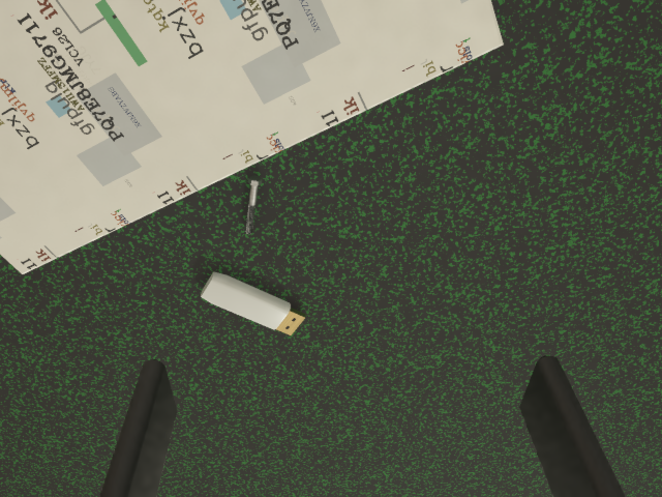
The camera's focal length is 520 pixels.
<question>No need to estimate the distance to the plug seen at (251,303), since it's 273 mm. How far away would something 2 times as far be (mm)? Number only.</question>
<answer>546</answer>
